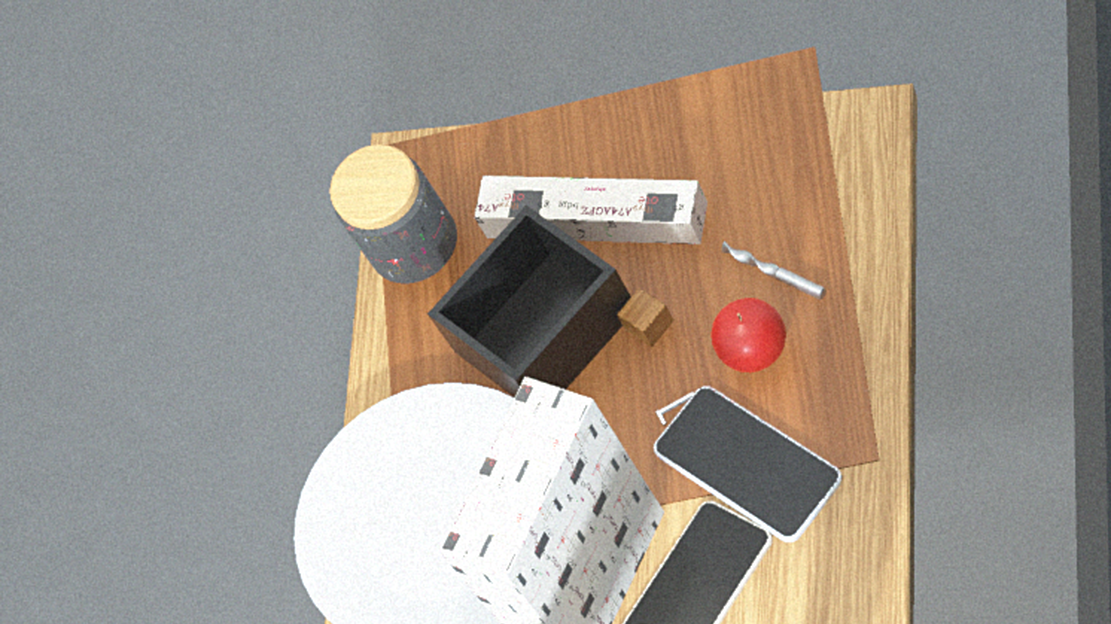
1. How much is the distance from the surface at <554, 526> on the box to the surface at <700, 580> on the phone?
~0.2 m
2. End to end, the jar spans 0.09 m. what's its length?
0.09 m
